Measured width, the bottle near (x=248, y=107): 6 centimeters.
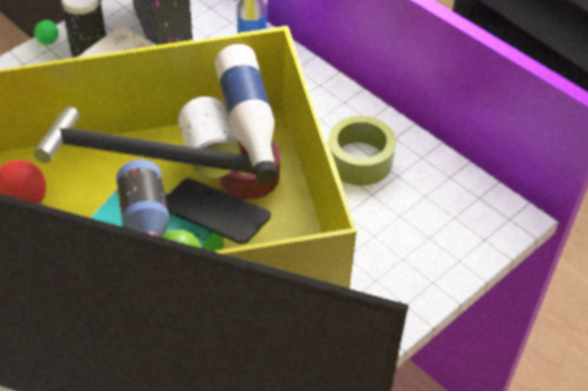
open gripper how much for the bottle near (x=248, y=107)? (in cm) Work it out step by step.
Actual span = 6.0 cm (as stated)
There's nothing to calculate: the width is 6.0 cm.
